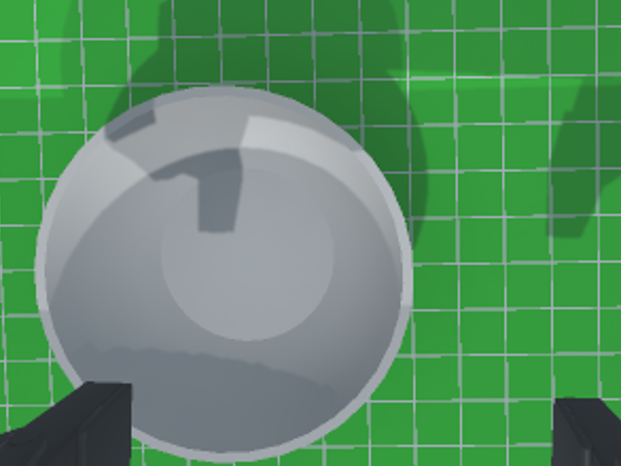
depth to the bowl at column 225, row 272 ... 21.9 cm
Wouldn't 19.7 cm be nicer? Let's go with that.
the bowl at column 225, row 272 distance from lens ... 21.9 cm
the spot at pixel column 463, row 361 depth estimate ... 21.7 cm
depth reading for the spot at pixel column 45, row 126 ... 22.3 cm
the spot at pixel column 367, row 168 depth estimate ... 17.7 cm
